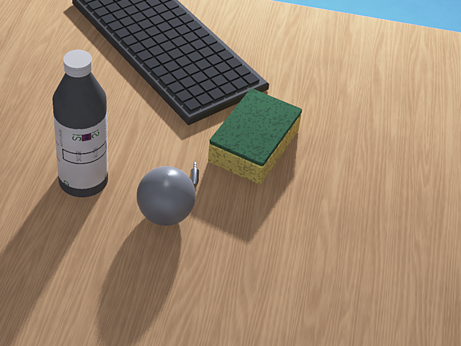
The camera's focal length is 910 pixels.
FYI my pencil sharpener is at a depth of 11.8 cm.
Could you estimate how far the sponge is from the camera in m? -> I'd say 1.091 m.
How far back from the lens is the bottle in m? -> The camera is 0.983 m from the bottle.
